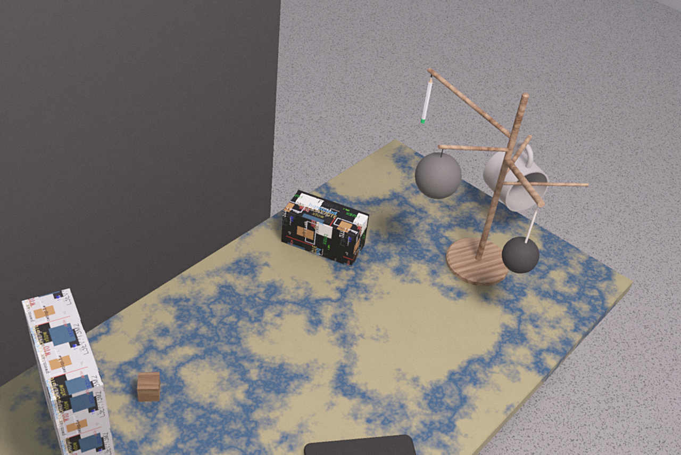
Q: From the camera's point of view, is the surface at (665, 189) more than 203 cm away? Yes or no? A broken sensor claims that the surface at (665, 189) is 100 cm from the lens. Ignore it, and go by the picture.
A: Yes.
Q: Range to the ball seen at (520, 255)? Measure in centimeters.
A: 125 cm.
